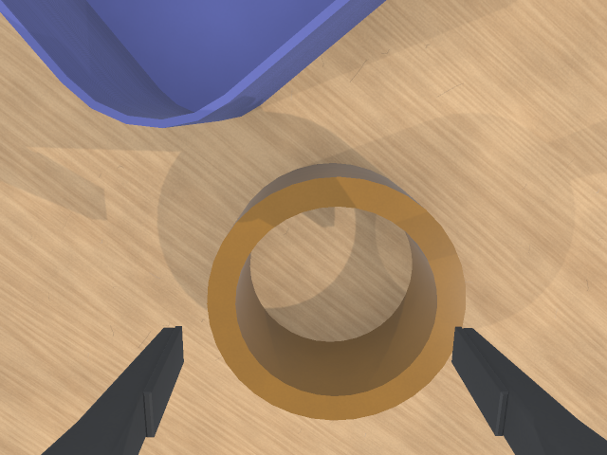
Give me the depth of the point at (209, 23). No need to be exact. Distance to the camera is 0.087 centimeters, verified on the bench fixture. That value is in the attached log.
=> Roughly 21 centimeters. The 0.087 centimeters figure must have the wrong number or unit.
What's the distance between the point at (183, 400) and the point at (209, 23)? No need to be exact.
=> about 18 centimeters
